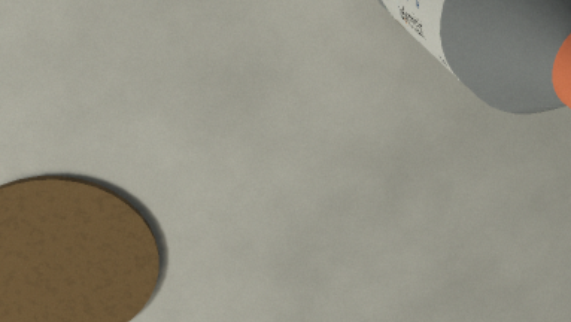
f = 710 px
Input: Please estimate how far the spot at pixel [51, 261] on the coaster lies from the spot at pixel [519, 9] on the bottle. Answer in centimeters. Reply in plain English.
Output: As the crow flies, the spot at pixel [51, 261] on the coaster to the spot at pixel [519, 9] on the bottle is 25.5 centimeters.
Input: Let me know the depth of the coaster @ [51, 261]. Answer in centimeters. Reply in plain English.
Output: The distance between the lens and the coaster @ [51, 261] is 35.7 centimeters.
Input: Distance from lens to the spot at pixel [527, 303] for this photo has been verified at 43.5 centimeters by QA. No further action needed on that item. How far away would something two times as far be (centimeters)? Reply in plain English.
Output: That would be 87 centimeters.
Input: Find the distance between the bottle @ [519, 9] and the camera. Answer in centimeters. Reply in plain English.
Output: The camera is separated from the bottle @ [519, 9] by 21 centimeters.
